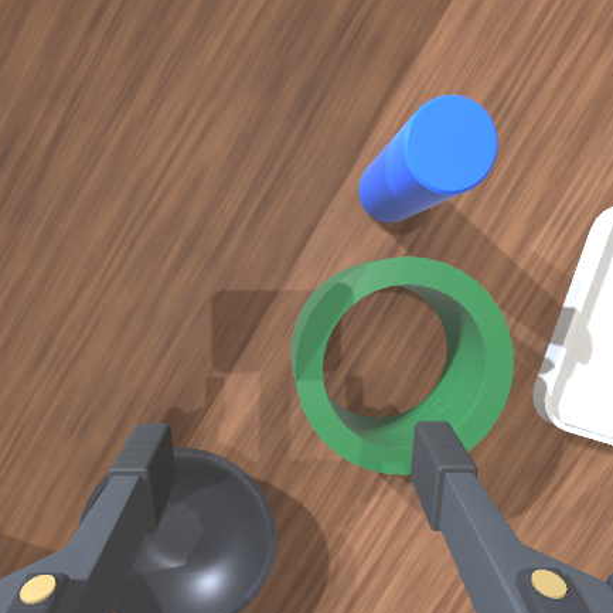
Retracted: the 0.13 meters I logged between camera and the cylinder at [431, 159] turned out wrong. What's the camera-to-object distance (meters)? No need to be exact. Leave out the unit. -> 0.16
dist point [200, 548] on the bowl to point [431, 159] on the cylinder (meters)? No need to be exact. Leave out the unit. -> 0.23
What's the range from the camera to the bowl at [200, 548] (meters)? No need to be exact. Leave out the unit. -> 0.25
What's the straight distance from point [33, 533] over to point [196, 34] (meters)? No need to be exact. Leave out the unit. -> 0.28
